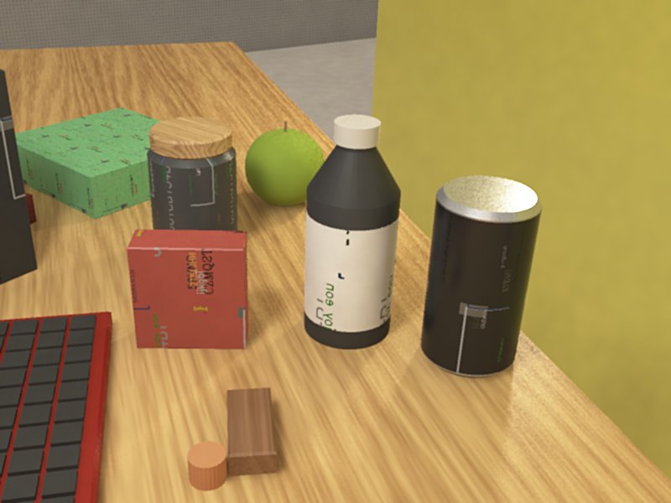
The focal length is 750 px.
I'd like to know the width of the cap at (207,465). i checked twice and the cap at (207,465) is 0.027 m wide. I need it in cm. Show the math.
Real size = 2.7 cm (as stated)
There's nothing to calculate: the width is 2.7 cm.
